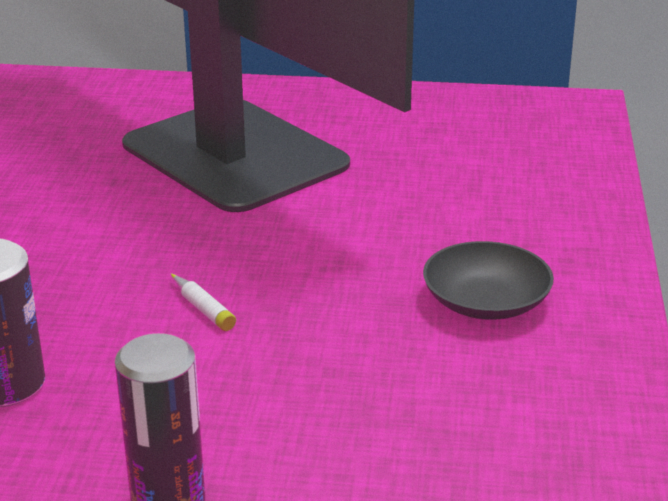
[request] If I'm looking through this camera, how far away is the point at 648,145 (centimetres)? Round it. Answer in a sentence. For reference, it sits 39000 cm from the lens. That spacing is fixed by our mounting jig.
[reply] I think there's been a mix-up: it looks like 279 cm, not 39000 cm.
